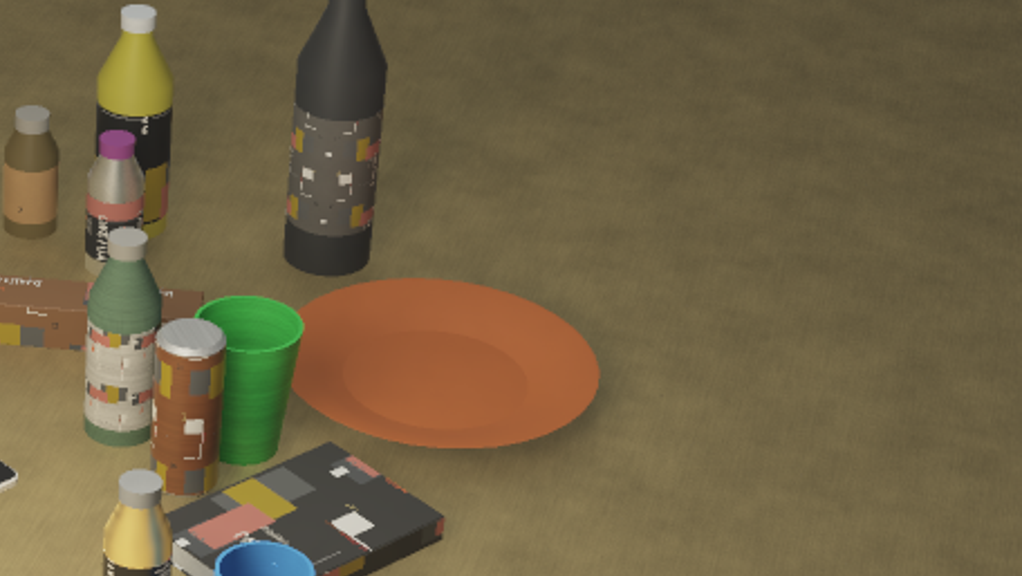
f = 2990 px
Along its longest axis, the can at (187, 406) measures 14 cm.
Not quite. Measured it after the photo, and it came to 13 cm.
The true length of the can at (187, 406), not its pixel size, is 13 cm.
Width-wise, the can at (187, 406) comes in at 5 cm.
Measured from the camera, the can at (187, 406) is 209 cm away.
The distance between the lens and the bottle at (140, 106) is 238 cm.
